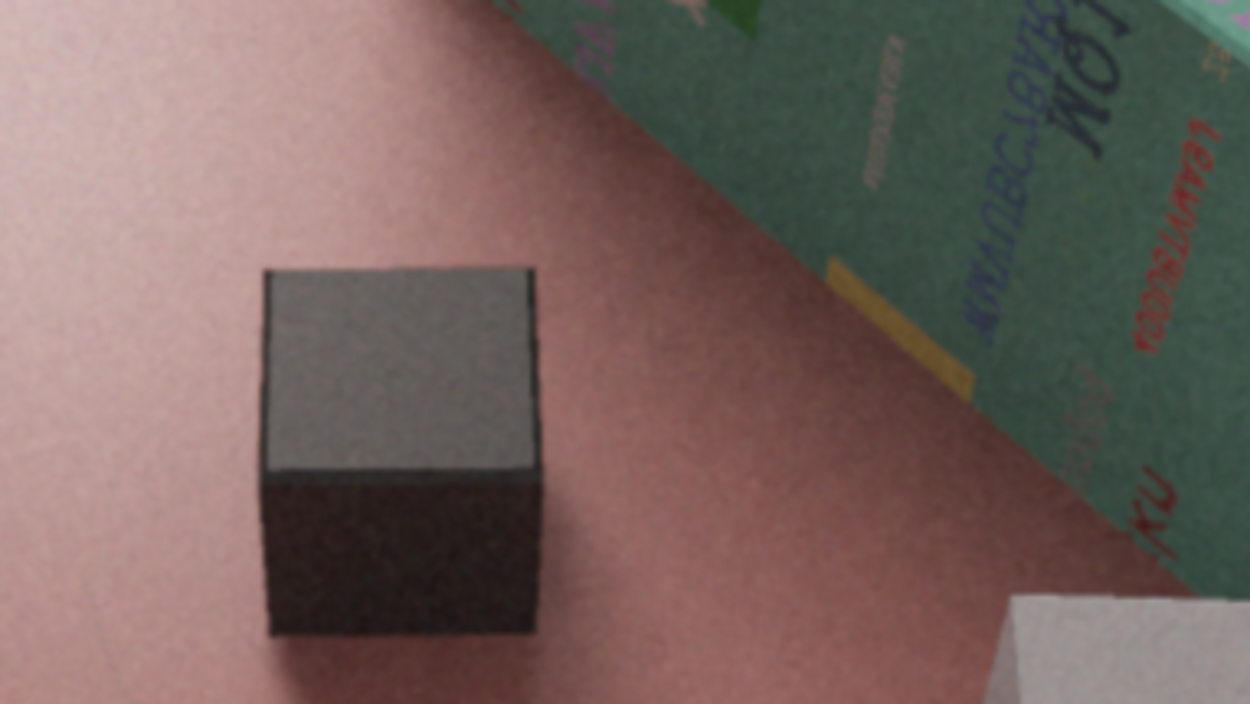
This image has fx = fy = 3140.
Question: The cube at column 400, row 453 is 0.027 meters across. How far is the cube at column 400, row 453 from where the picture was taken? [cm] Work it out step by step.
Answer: Physical size = 2.7 cm, as given
Endpoints: (260, 453), (541, 453)
Apparent size = 541 − 260 = 281 px
Depth = focal length × physical size / apparent size = 3140 × 2.7 / 281 = 30.2 cm
